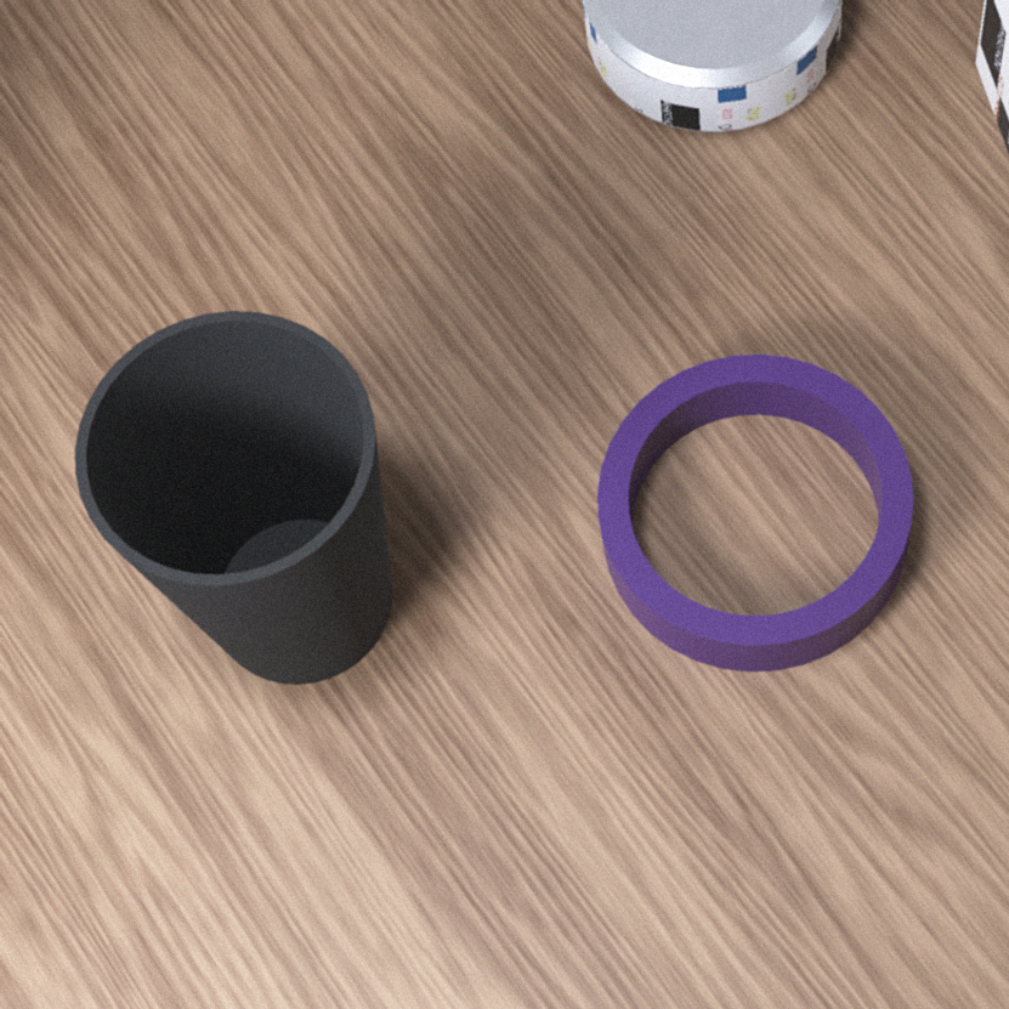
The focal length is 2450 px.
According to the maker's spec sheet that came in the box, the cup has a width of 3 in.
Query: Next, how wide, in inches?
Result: 3 in
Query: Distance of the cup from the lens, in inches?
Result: approximately 28.9 in
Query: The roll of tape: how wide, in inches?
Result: approximately 3.7 in
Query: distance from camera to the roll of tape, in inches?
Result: approximately 29.9 in
